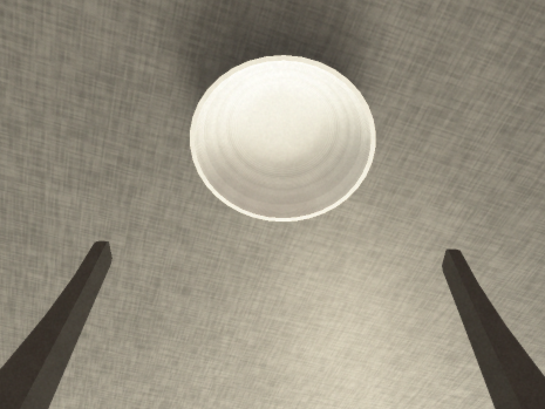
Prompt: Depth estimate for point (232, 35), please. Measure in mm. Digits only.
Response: 300

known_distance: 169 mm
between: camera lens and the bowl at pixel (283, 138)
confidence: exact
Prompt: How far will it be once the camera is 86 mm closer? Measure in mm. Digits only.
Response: 83

